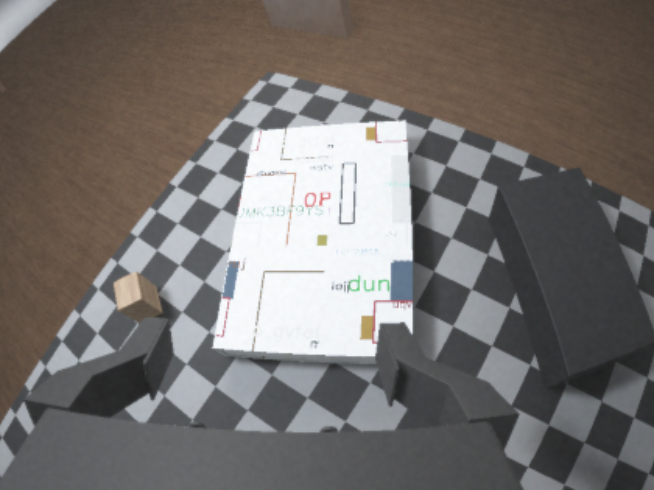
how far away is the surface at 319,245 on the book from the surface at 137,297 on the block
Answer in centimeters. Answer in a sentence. I'd say 15.9 cm.
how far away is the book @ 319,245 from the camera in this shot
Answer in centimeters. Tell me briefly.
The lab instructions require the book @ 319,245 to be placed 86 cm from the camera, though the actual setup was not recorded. Close to 32.9 cm.
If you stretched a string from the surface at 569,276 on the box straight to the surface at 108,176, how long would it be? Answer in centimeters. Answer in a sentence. The distance is about 184.3 cm.
